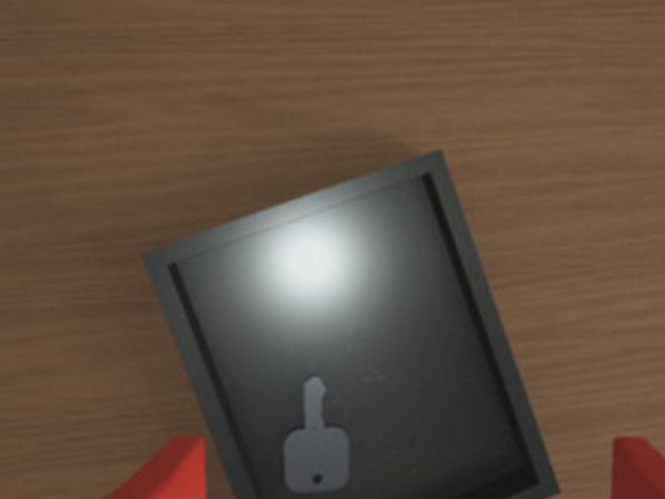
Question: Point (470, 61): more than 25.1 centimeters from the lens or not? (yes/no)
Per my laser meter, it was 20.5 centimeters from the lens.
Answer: No.

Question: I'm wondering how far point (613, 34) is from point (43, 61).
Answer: 17.5 centimeters.

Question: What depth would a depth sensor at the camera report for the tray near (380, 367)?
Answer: 20.4 centimeters.

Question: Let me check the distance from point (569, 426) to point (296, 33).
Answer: 15.2 centimeters.

